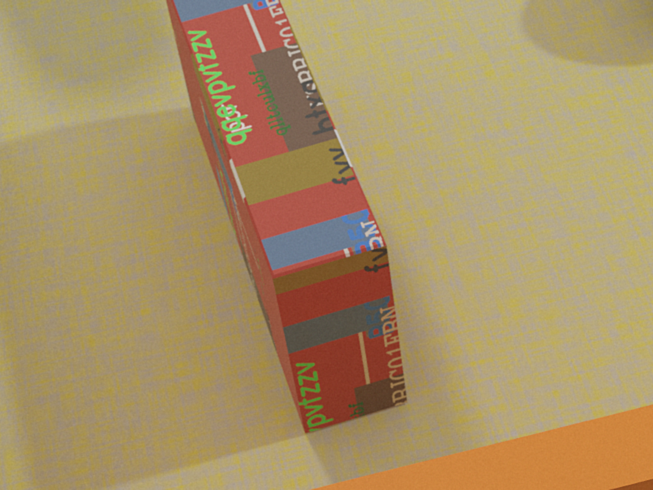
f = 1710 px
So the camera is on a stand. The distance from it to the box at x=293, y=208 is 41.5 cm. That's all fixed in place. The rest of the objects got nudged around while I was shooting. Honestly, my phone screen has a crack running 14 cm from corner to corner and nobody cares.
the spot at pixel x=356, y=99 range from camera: 53.1 cm
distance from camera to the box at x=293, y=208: 41.5 cm
